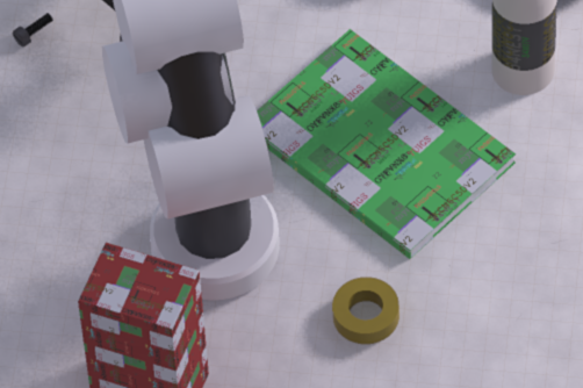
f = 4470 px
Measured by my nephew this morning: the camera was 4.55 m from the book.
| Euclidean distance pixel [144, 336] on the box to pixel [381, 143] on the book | 0.42 m. |
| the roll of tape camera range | 4.46 m. |
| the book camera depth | 4.55 m. |
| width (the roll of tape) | 0.07 m. |
